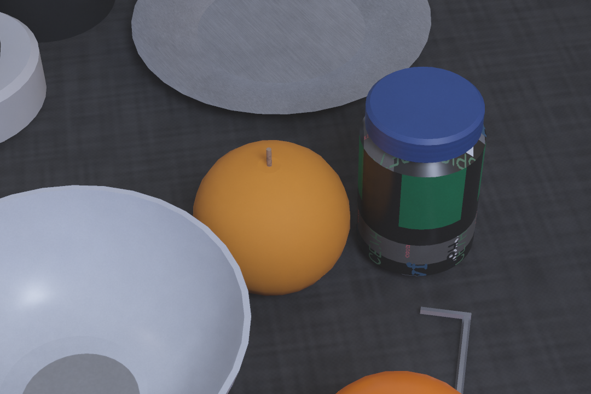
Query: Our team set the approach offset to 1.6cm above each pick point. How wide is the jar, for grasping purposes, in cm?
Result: about 5.9cm
